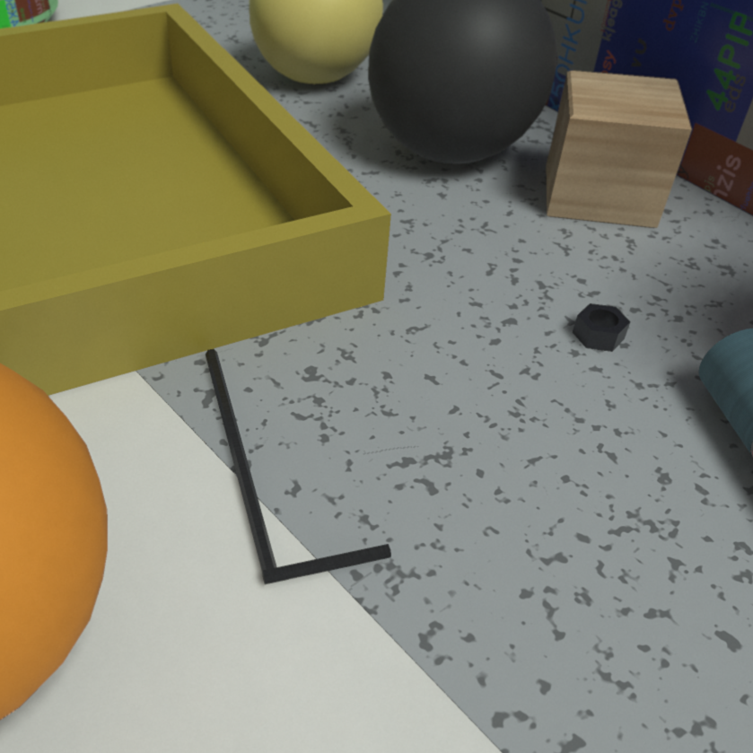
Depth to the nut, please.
Its depth is about 9.2 inches.
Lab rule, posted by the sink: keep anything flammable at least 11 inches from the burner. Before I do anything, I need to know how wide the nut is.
Approximately 0.6 inches.
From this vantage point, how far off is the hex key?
Estimated at 7.5 inches.
